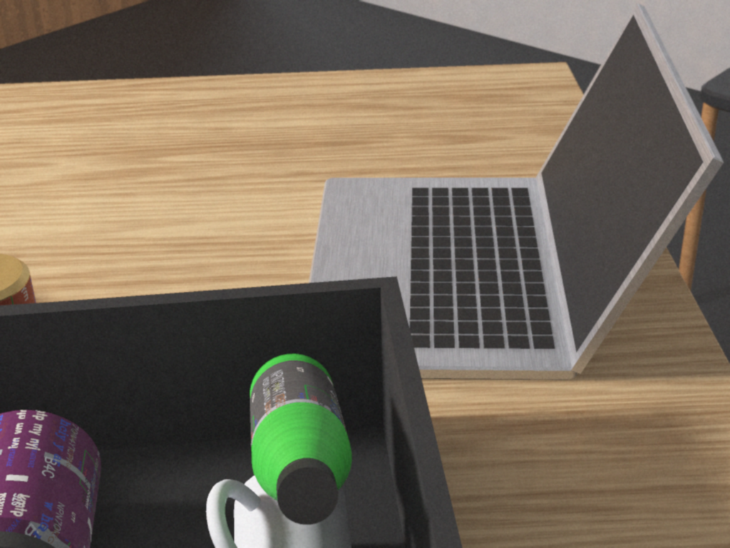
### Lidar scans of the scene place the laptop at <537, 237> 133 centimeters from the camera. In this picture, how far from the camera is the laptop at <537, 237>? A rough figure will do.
133 centimeters

